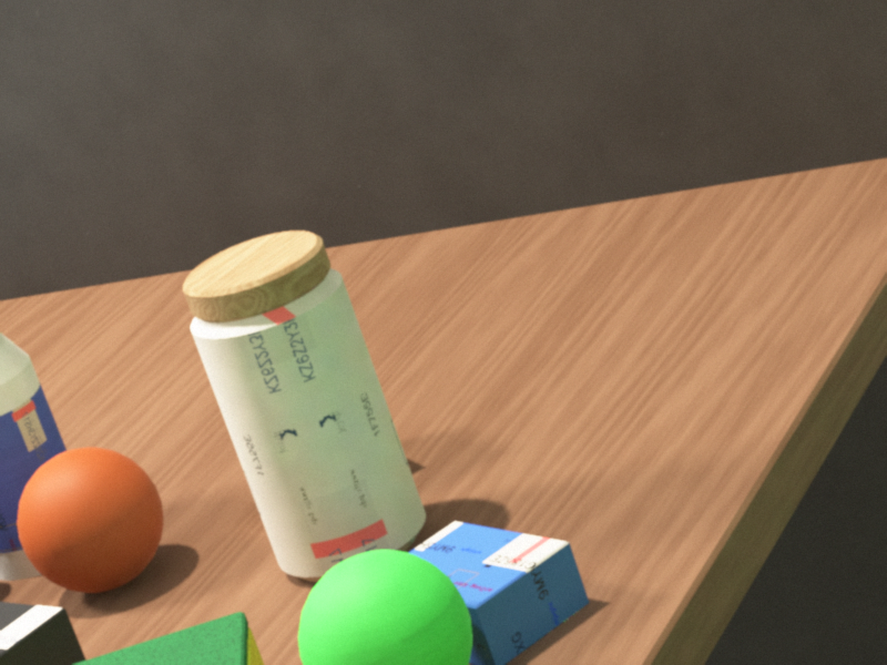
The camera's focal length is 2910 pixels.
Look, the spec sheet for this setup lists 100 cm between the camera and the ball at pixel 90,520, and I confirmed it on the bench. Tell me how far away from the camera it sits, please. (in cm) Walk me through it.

Depth = 100.0 cm (as stated)
No estimate is needed, so the answer is 100.0 cm.
